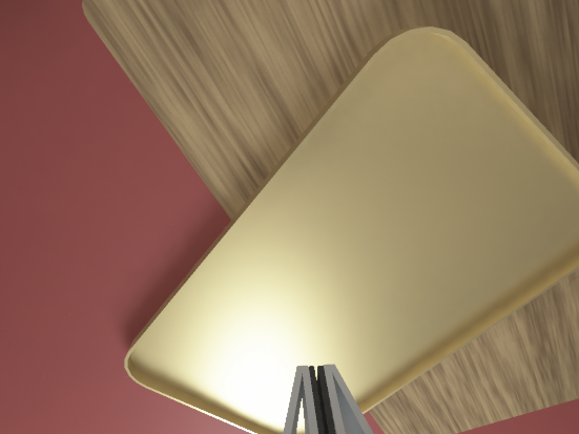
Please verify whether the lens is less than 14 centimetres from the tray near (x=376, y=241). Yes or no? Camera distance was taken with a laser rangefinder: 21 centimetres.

no

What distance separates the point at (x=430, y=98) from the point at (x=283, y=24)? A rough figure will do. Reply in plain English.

8 centimetres

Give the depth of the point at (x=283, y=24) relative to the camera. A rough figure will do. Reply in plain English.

Depth: 16 centimetres.

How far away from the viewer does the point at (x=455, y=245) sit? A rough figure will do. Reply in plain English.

The camera is 21 centimetres from the point at (x=455, y=245).

